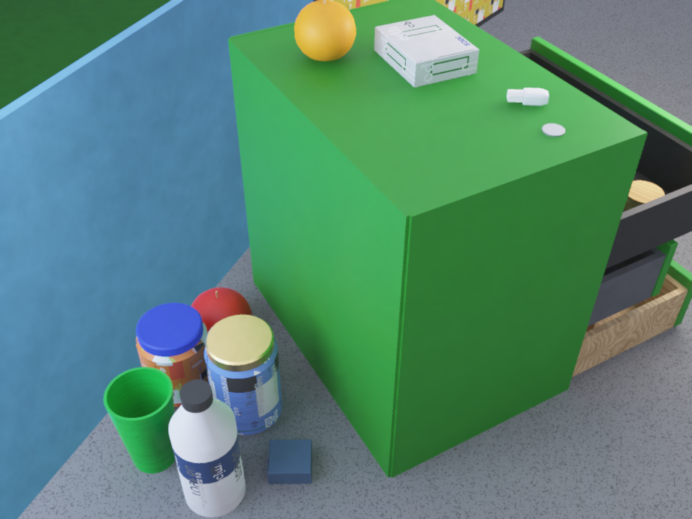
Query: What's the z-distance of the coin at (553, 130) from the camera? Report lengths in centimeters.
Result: 69 cm
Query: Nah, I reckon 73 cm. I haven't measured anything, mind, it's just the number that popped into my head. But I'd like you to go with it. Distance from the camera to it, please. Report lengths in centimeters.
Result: 69 cm
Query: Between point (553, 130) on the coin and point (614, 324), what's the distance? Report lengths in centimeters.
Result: 32.6 cm
